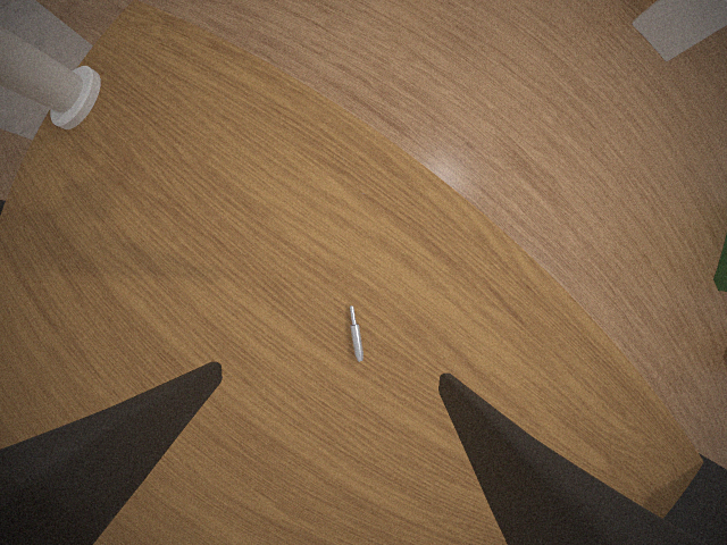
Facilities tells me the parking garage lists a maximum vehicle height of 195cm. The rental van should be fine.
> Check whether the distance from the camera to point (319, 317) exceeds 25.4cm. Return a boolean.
true
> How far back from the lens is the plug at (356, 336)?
29.3cm
